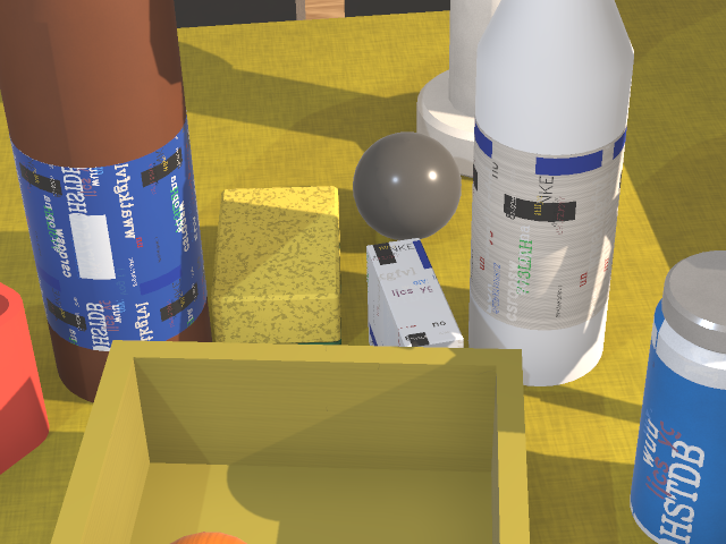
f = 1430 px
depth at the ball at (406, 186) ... 33.2 in
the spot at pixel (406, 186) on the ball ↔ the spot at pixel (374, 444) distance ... 7.4 in
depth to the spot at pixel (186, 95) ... 40.7 in
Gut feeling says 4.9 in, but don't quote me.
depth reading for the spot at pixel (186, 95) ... 40.7 in
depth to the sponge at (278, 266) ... 31.6 in
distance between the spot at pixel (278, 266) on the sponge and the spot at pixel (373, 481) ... 5.7 in
